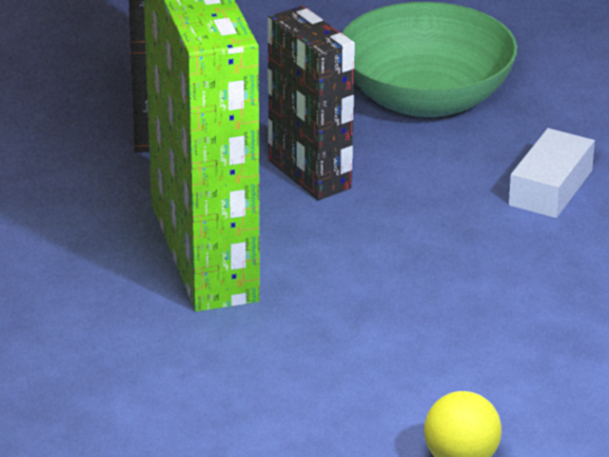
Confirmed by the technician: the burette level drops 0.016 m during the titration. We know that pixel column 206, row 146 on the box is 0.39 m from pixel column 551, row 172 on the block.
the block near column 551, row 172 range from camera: 2.33 m
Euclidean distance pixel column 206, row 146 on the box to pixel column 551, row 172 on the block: 0.39 m
